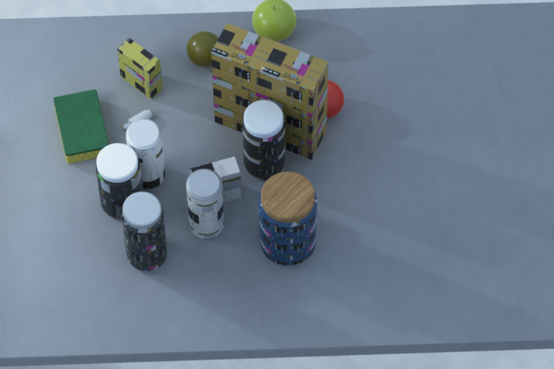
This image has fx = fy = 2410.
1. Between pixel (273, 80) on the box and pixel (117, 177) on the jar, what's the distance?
0.27 m
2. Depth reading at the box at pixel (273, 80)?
3.56 m
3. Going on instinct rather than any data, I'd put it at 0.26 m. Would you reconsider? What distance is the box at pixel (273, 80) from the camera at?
3.56 m
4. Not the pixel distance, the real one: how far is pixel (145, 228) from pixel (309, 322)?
0.29 m
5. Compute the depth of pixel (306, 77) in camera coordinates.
3.55 m
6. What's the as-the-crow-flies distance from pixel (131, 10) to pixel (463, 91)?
1.14 m
